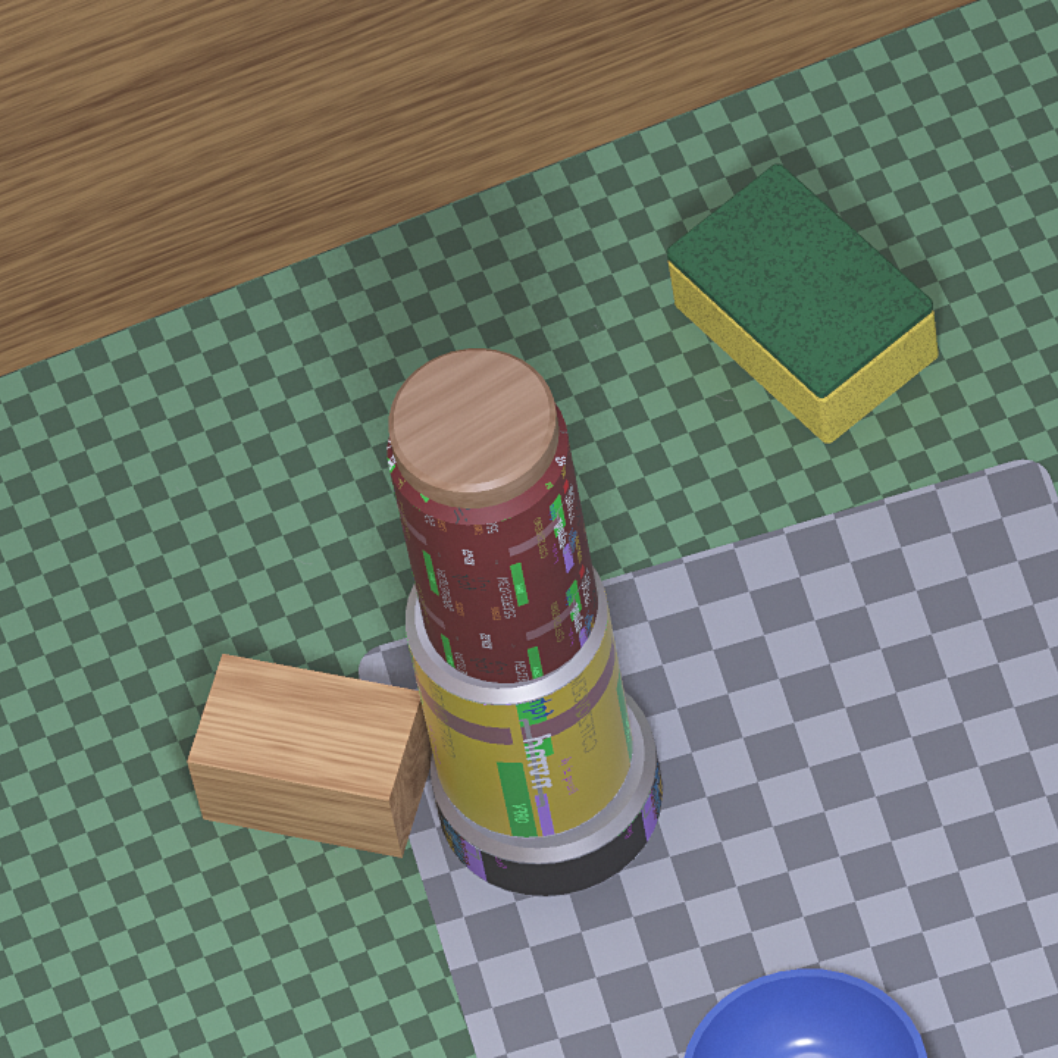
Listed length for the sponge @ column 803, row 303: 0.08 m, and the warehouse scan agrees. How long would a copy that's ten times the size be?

0.8 m

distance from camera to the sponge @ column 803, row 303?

2.58 m

